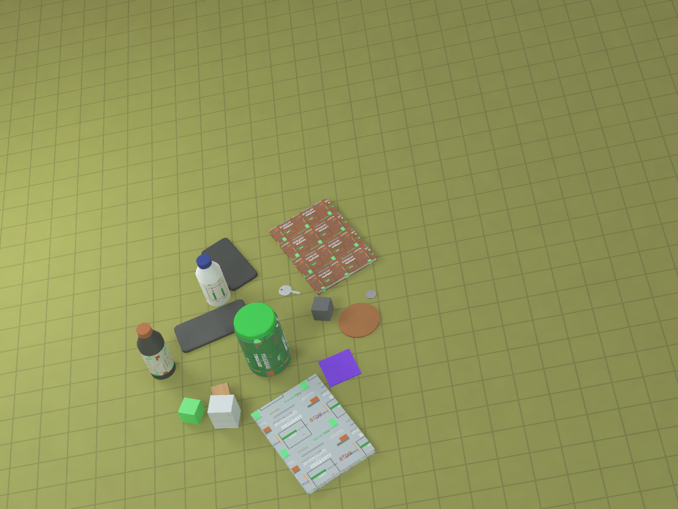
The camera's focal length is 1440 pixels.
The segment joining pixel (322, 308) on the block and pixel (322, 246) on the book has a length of 0.19 metres.
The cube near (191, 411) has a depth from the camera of 2.83 metres.
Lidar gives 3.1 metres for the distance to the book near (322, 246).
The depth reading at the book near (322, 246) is 3.1 metres.
